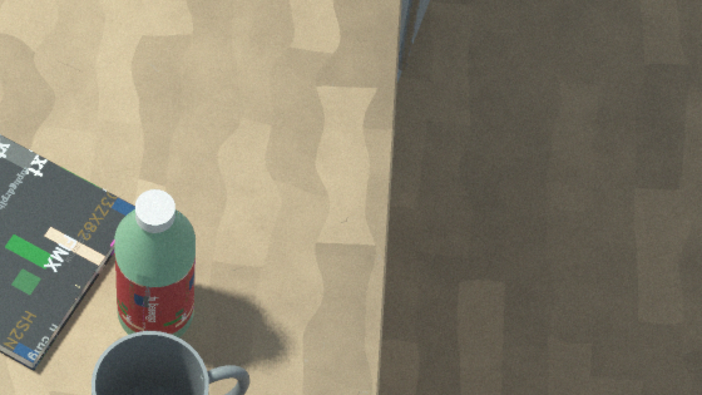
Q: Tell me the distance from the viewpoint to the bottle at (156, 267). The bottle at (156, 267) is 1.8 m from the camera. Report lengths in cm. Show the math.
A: Depth = 180.0 cm, as given
So the depth is 180.0 cm.
